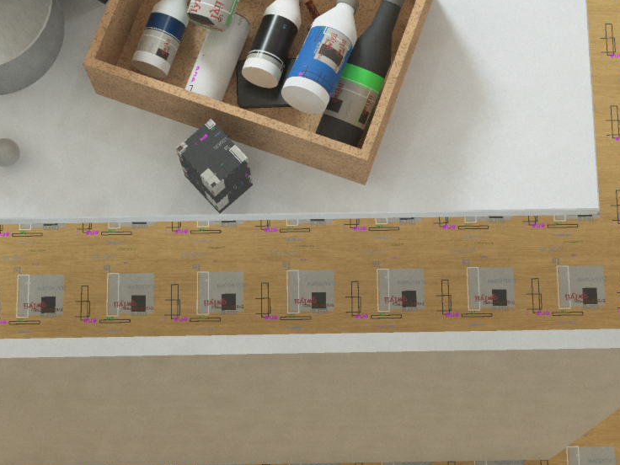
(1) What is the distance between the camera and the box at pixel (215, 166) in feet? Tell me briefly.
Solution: Roughly 6.6 ft.
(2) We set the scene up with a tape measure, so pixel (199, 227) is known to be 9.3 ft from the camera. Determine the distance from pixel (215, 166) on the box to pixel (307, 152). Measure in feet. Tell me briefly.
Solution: I get 0.5 ft.
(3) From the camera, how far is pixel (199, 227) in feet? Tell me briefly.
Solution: 9.3 ft from the camera.
